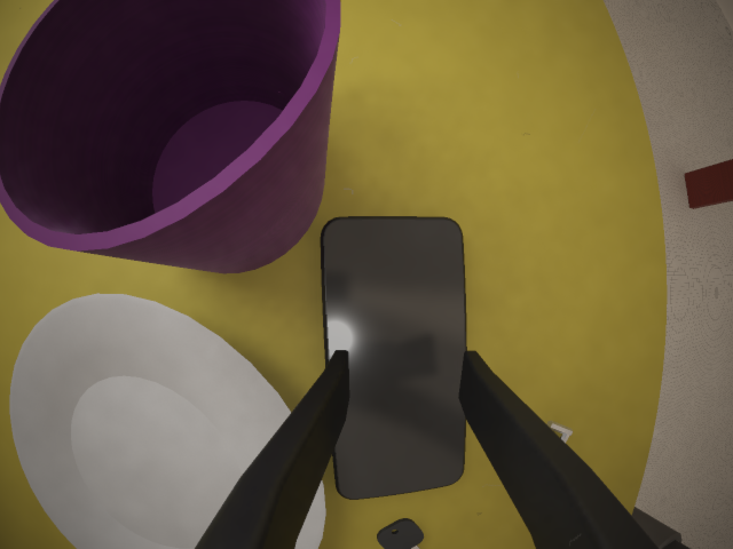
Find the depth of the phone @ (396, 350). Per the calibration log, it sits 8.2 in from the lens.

8.2 in

